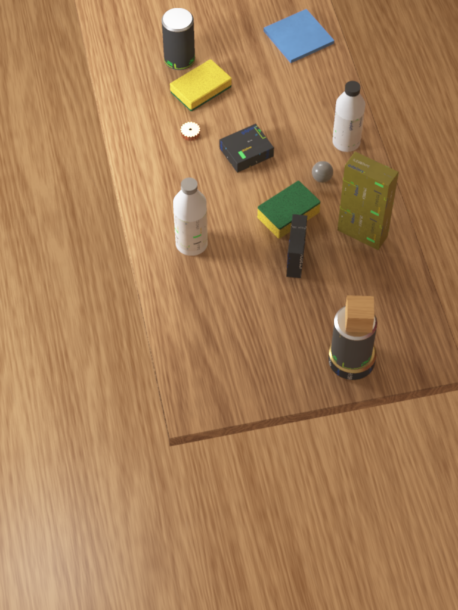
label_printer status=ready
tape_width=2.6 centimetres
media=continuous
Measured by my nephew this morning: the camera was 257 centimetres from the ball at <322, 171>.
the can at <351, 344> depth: 226 centimetres
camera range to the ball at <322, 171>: 257 centimetres
